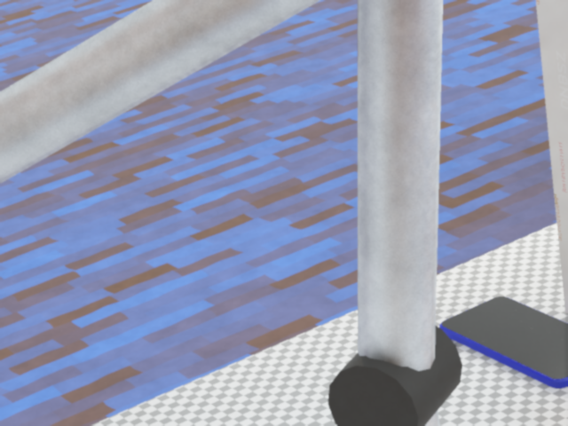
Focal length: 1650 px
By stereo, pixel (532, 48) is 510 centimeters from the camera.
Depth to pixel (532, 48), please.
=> 510 centimeters
